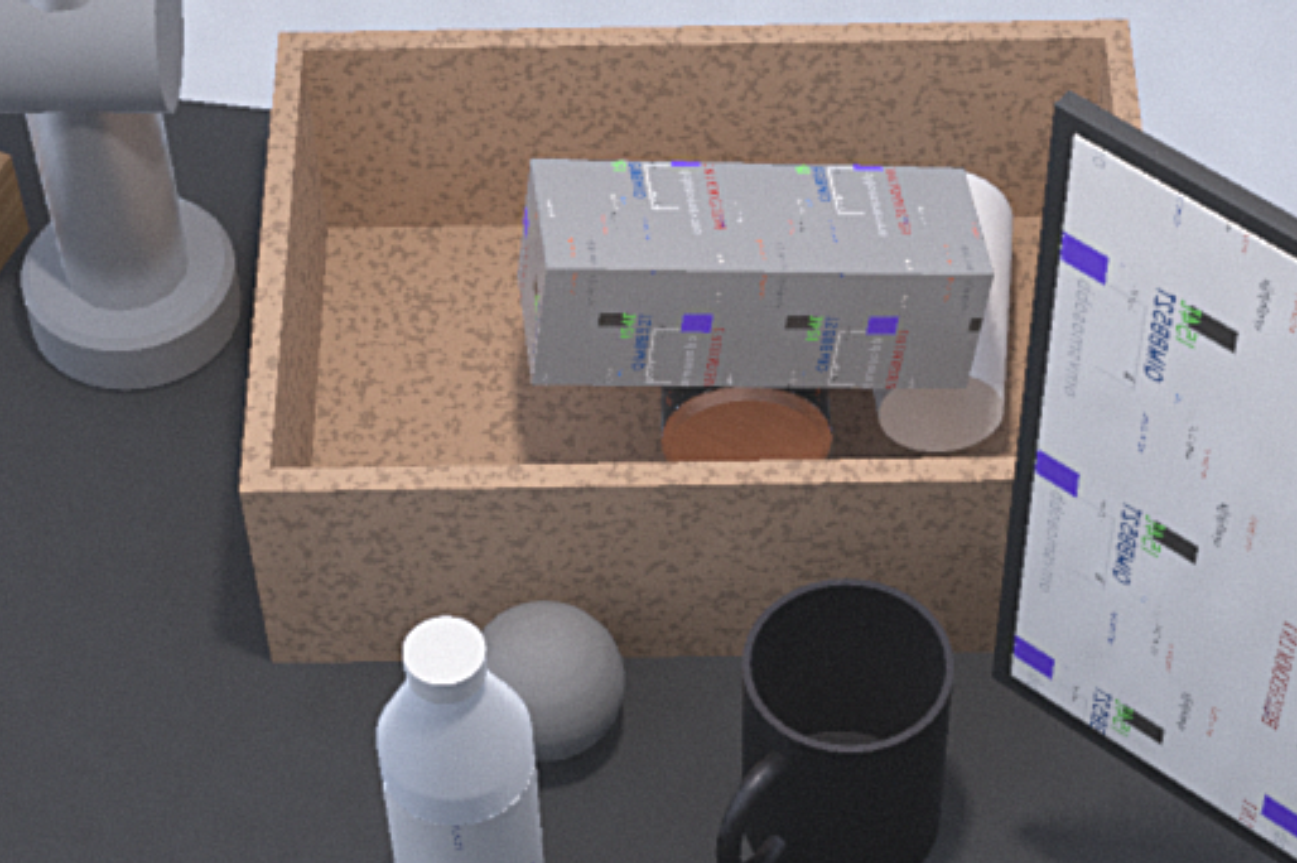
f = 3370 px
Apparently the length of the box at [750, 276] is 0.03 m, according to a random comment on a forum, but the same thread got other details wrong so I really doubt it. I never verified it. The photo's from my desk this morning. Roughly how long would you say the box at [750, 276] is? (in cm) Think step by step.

Depth ≈ 139.6 cm
Endpoints: (518, 272), (992, 276)
Apparent span = √((992 − 518)² + (276 − 272)²) = 474 px
Real span = depth × apparent span / focal length = 139.6 × 474 / 3370 = 19.6 cm
